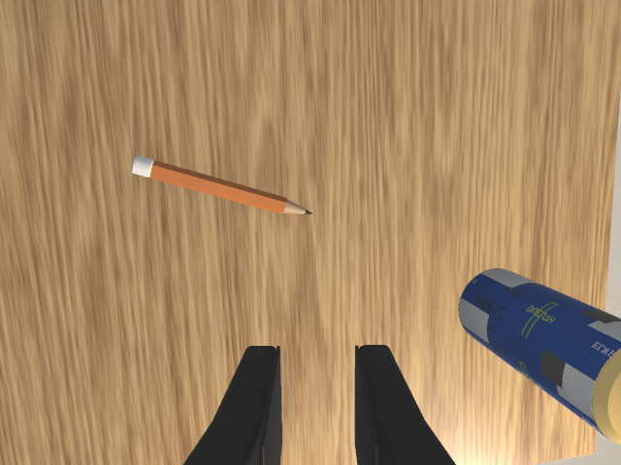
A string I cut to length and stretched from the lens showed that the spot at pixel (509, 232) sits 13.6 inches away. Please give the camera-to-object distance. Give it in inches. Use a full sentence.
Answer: Seen from the camera, the spot at pixel (509, 232) lies at a depth of 13.6 inches.
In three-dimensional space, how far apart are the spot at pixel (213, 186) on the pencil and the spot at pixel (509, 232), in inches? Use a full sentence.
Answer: The direct distance between the spot at pixel (213, 186) on the pencil and the spot at pixel (509, 232) works out to 8 inches.
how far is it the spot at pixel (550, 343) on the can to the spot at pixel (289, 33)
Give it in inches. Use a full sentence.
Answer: The segment joining the spot at pixel (550, 343) on the can and the spot at pixel (289, 33) has a length of 8.7 inches.
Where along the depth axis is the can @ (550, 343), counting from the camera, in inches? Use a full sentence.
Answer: The can @ (550, 343) has a depth from the camera of 10 inches.
